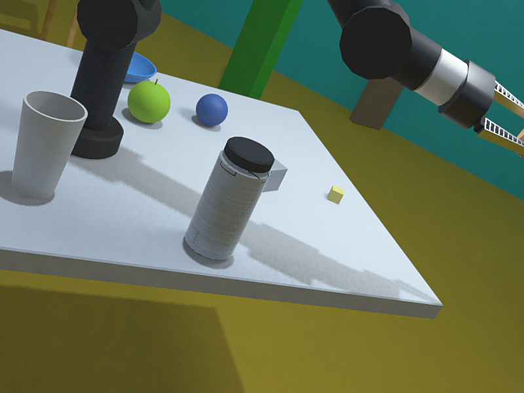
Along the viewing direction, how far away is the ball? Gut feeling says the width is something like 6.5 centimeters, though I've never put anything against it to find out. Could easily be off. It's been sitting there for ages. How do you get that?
Real size ≈ 5.4 cm
Endpoints: (196, 110), (227, 110)
Apparent size = 227 − 196 = 31 px
Focal length ≈ 650 px
Depth = focal length × real size ÷ apparent size = 650 × 5.4 ÷ 31 = 113.2 cm
